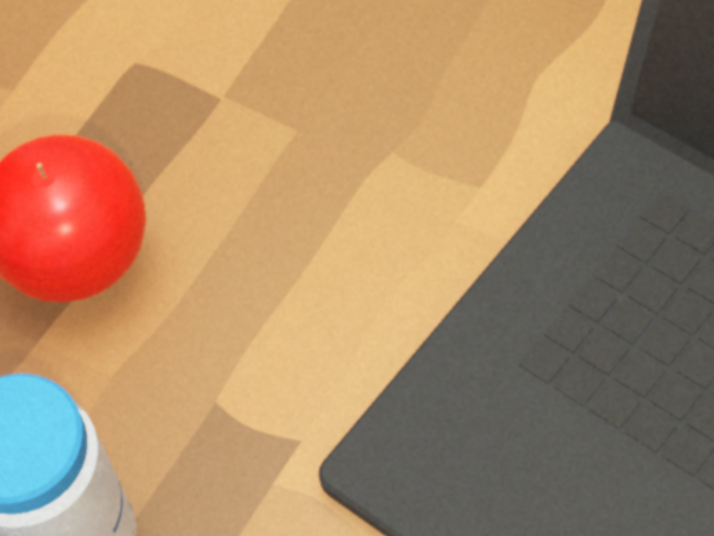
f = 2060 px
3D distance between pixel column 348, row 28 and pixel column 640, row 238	8 inches
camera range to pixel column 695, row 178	38 inches
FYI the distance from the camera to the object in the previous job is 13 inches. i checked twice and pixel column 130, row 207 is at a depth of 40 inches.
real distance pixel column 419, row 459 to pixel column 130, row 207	7 inches
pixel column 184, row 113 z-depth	44 inches
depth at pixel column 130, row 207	40 inches
